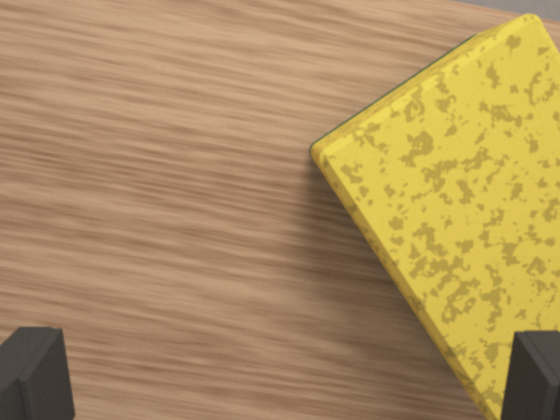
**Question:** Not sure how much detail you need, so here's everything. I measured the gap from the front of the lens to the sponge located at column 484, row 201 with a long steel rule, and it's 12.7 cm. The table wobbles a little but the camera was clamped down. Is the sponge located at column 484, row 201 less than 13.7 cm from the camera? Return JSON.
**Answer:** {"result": true}

